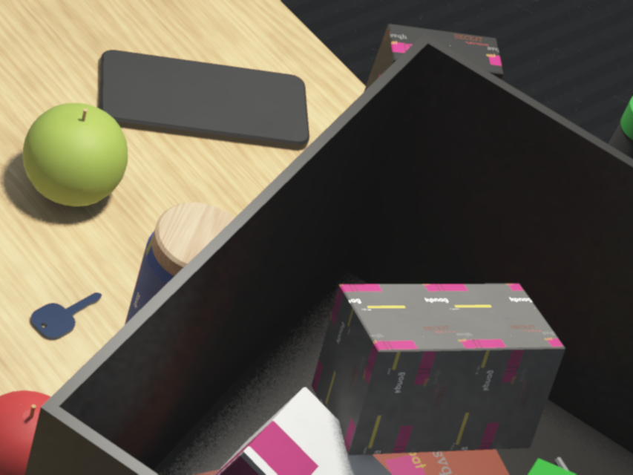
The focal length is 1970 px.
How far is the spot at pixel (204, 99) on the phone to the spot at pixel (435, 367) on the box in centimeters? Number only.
41.8
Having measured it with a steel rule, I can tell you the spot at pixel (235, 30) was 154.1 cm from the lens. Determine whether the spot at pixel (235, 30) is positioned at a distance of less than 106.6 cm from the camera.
No.
